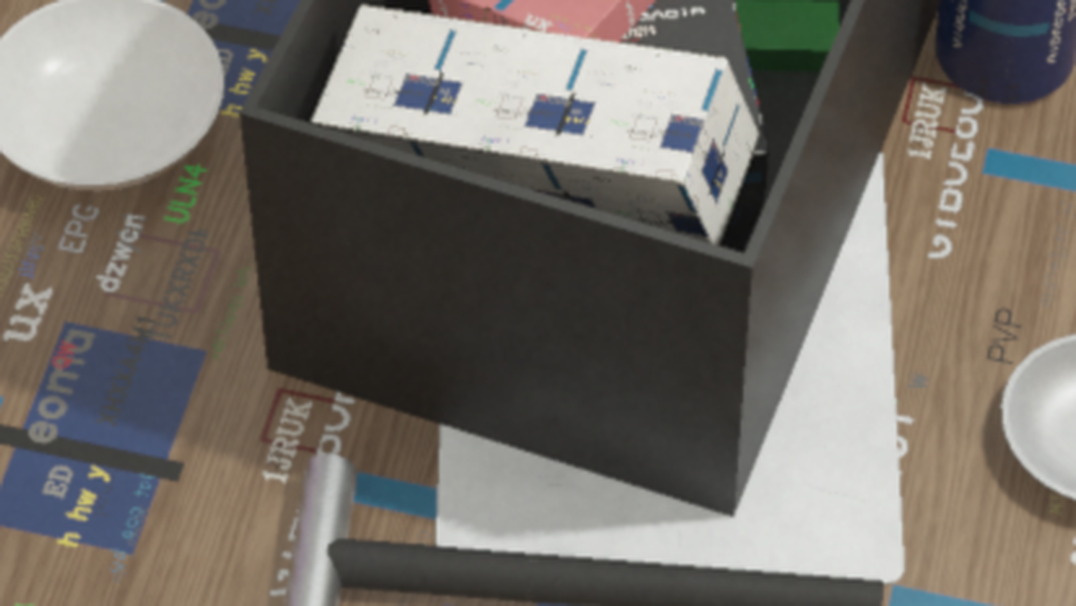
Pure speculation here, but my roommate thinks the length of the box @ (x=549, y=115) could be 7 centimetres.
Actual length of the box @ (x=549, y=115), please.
21 centimetres.
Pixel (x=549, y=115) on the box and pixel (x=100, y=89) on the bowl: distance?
38 centimetres.
